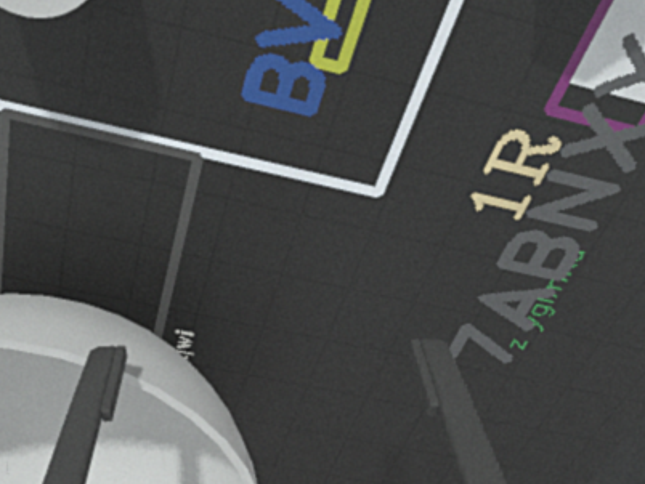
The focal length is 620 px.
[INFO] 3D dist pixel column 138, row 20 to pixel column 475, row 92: 10.3 cm
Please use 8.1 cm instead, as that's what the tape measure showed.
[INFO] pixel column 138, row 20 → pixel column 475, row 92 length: 8.1 cm
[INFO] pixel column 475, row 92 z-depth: 15.4 cm
